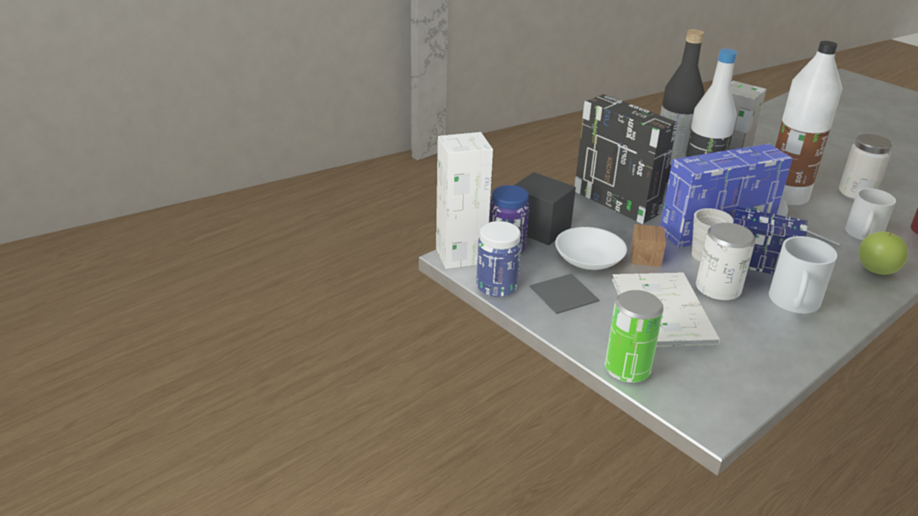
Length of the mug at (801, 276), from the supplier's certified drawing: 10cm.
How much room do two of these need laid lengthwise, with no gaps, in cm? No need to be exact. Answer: That would be 20cm.
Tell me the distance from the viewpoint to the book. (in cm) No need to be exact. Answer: 105cm from the camera.
